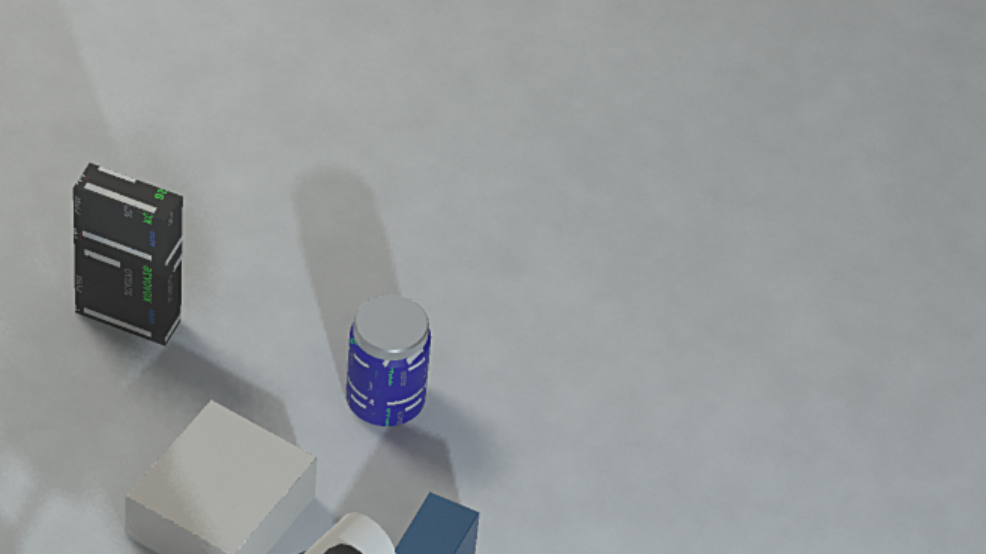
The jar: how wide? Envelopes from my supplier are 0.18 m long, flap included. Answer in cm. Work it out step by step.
Distance: about 378.7 cm
Endpoints: (349, 357), (428, 363)
Apparent size = sqrt((428 - 349)^2 + (363 - 357)^2) = 79 px
Focal length: about 4110 px
True size = distance * apparent size / focal length = 378.7 * 79 / 4110 = 7.3 cm
